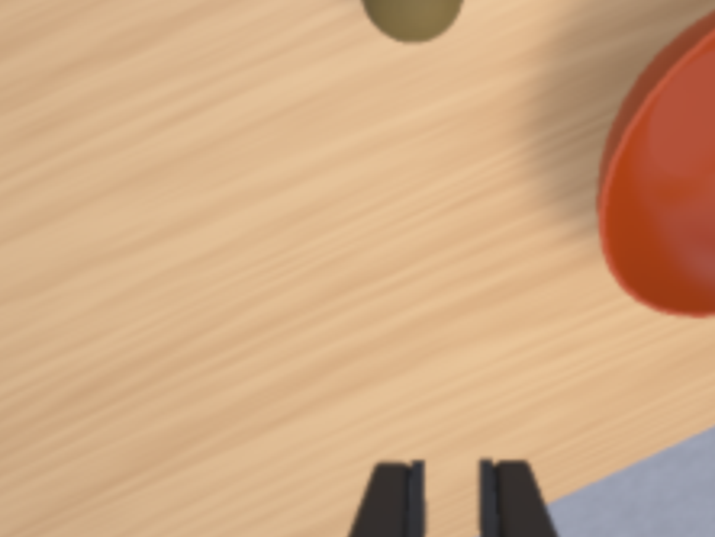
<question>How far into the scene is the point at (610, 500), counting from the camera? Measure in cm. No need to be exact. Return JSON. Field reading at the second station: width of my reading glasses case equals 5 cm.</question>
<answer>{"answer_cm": 220}</answer>
